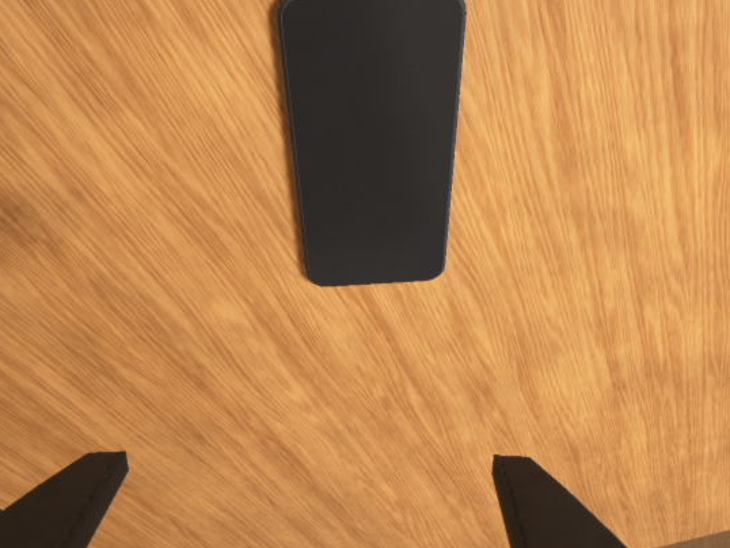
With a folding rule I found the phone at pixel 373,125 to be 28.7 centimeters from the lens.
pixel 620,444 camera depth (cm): 49.9
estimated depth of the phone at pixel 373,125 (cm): 28.7
